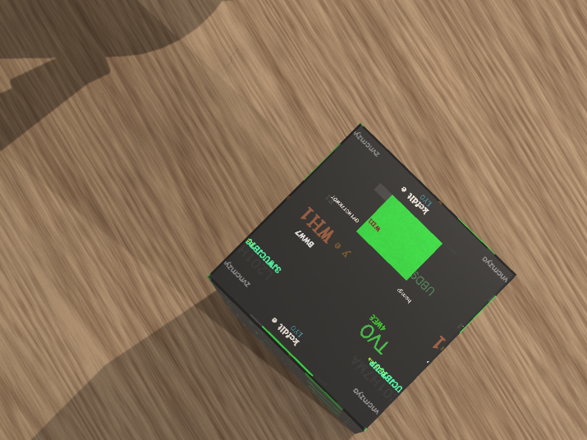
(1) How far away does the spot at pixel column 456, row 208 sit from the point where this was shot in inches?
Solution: Roughly 29.8 inches.
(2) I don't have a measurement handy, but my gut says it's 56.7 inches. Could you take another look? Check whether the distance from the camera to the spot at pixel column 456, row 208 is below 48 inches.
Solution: Yes.
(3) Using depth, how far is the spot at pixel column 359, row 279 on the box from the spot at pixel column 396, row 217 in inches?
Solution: Roughly 0.9 inches.
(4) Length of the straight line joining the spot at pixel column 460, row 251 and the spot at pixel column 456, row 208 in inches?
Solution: Roughly 7.3 inches.
